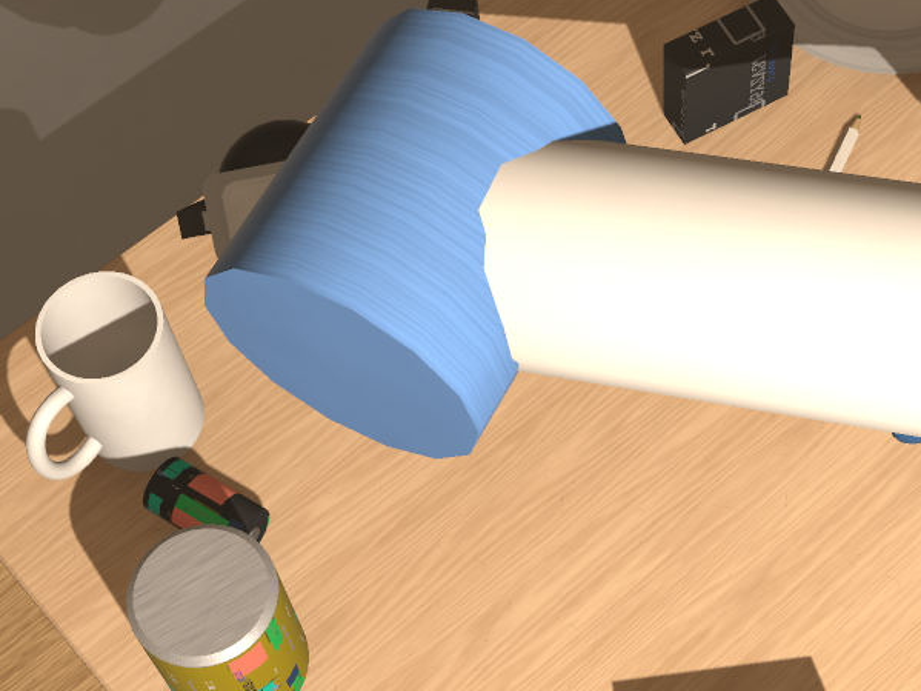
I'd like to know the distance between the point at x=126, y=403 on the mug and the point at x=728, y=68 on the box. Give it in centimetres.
39.3cm
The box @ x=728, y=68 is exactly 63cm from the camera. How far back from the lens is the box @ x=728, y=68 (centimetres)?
63cm
